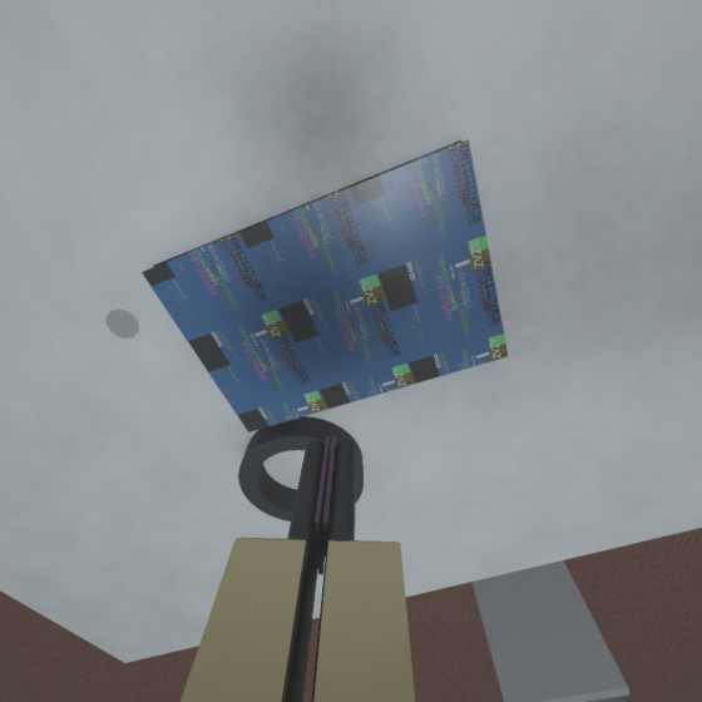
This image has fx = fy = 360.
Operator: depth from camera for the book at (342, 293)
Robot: Around 22.9 cm.
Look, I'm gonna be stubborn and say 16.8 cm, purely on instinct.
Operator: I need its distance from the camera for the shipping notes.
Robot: Around 22.9 cm.
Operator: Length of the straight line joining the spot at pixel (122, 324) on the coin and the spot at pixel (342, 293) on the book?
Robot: Around 16.1 cm.
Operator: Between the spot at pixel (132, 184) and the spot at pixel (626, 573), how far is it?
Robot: Around 252.8 cm.
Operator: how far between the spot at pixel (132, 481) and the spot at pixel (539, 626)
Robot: Around 175.2 cm.
